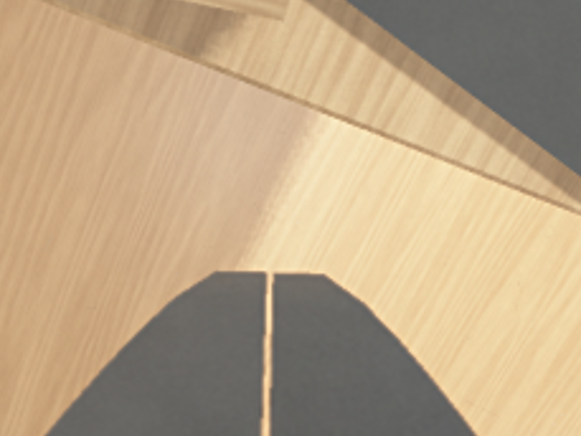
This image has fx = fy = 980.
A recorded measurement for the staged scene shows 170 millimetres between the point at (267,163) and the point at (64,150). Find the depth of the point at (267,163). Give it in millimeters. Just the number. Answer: 831
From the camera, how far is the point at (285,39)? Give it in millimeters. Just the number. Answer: 183
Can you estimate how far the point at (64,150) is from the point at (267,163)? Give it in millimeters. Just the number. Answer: 170
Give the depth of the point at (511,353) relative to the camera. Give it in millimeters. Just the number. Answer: 932
